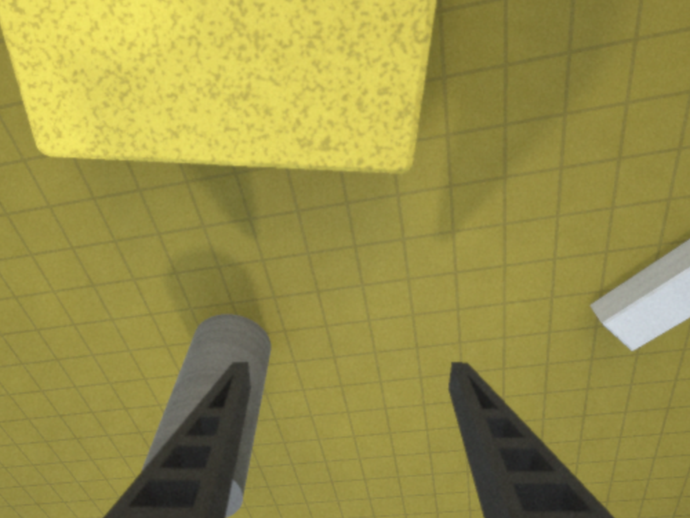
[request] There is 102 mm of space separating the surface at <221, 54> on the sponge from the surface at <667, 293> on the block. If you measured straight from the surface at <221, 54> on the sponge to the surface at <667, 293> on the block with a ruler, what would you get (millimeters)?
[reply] 102
